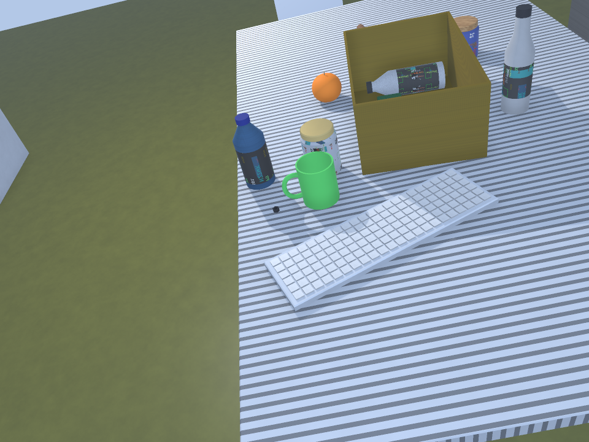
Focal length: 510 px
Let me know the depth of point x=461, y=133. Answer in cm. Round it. 102 cm.
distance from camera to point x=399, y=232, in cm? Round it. 92 cm.
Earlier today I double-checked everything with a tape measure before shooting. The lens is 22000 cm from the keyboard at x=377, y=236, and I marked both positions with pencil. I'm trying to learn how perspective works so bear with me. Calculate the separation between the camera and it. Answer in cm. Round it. I think there's been a mix-up: it looks like 93 cm, not 22000 cm.
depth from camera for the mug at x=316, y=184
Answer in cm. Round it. 100 cm.
